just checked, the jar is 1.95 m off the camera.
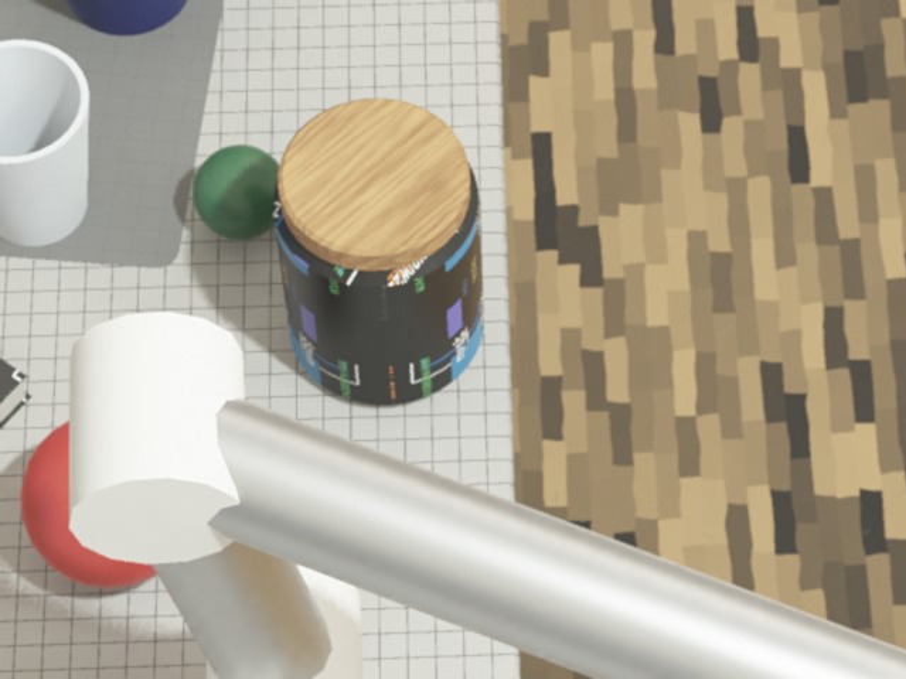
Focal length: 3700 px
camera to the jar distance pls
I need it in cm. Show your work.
Depth = 195.0 cm (given)
No estimate is needed, so the answer is 195.0 cm.
